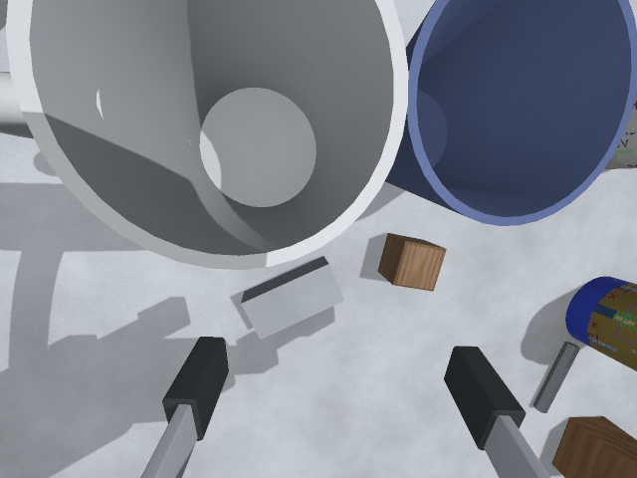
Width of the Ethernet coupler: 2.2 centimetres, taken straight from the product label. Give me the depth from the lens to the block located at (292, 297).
Roughly 14.7 centimetres
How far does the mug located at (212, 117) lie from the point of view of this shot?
Roughly 13.2 centimetres
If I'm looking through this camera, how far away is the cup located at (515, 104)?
Roughly 11.6 centimetres
